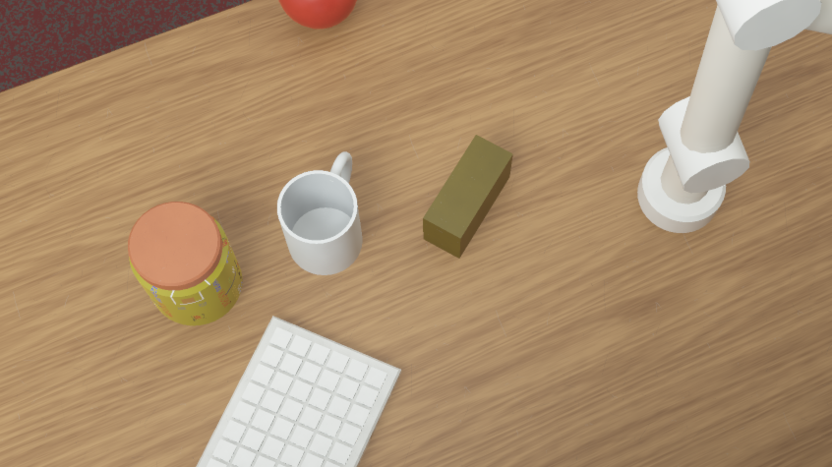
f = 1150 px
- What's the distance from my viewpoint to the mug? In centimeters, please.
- 110.9 cm
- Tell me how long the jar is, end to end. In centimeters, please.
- 12.1 cm
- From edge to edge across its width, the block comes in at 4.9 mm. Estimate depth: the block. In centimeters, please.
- 107.2 cm
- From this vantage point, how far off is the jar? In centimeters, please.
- 98.1 cm
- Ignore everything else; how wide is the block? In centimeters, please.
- I think there's been a mix-up: it looks like 4.9 cm, not 4.9 mm.
